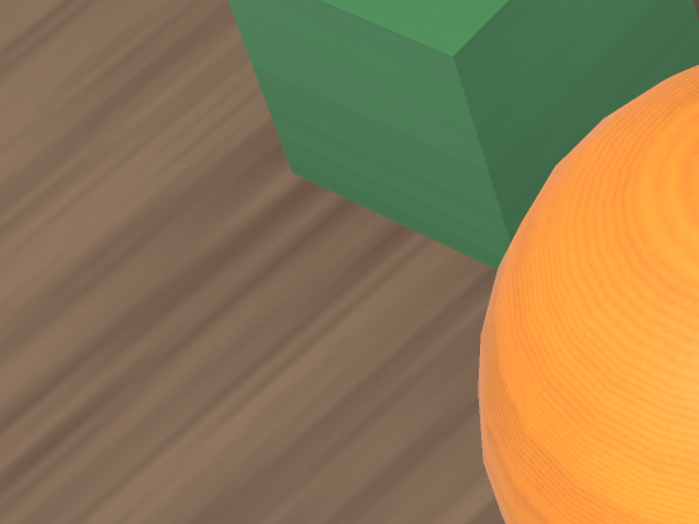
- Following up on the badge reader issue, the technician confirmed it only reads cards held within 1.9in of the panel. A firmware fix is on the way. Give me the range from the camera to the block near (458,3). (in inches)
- Around 15.2in.
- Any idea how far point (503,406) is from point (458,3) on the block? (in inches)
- Around 3in.
